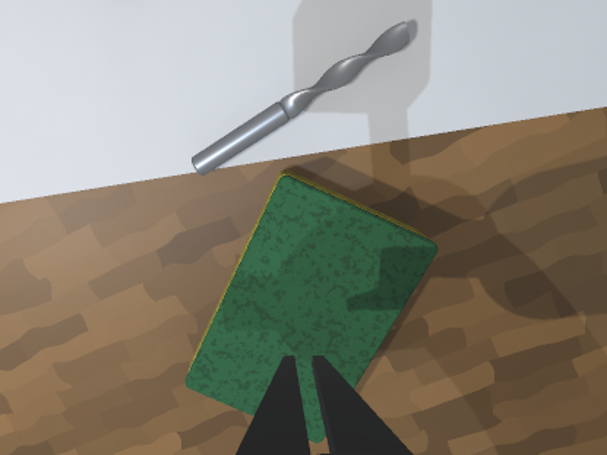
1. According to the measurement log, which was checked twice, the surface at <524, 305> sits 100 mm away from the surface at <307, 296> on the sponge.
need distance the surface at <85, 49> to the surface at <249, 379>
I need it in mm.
about 152 mm
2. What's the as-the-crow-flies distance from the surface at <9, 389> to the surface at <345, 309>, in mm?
about 177 mm
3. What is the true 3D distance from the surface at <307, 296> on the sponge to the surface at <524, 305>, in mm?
100 mm
